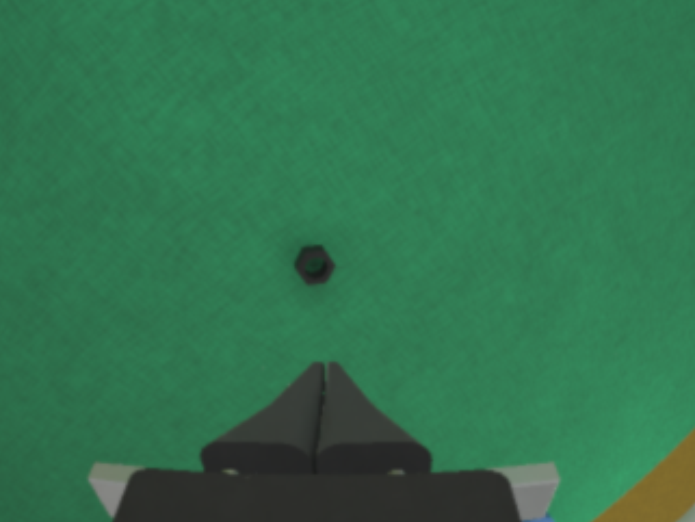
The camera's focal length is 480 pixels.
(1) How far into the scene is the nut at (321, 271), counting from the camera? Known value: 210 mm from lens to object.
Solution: It's 210 mm, as stated.
